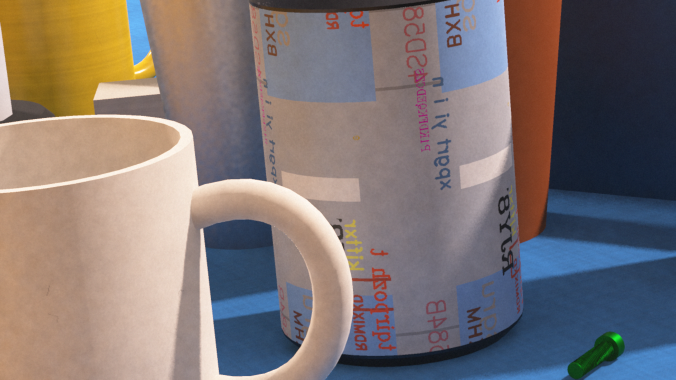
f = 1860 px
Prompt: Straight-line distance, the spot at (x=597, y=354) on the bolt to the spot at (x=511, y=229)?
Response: About 4.9 centimeters.

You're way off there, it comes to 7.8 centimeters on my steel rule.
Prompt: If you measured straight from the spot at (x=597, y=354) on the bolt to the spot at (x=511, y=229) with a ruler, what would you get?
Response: 7.8 centimeters.

